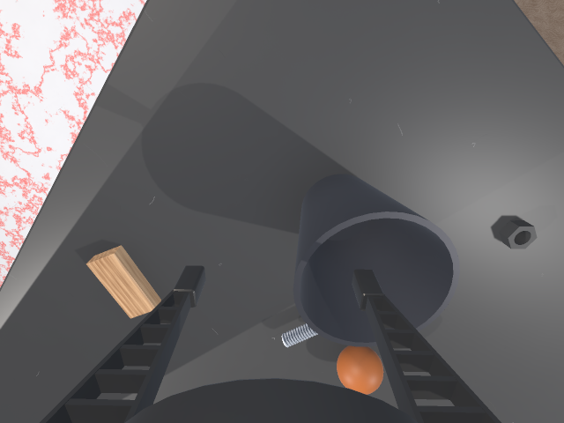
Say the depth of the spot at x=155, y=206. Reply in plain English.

I'd estimate 217 millimeters.

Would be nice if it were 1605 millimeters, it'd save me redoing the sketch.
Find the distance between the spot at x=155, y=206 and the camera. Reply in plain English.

I'd estimate 217 millimeters.

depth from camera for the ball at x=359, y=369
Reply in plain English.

Around 247 millimeters.

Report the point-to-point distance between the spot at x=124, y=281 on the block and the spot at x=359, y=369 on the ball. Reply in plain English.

My estimate is 199 millimeters.

